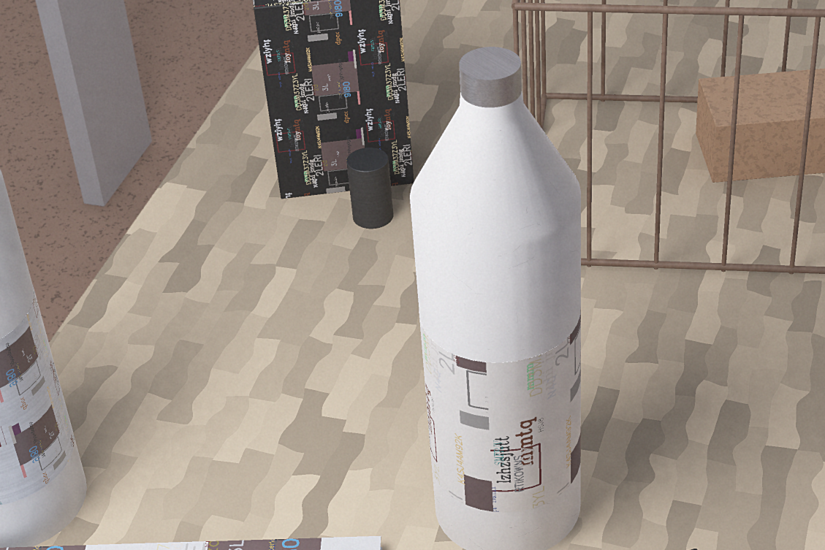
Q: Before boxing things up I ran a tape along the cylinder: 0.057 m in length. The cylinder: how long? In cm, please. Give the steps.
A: Physical span = 5.7 cm (as stated)
No estimate is needed, so the answer is 5.7 cm.
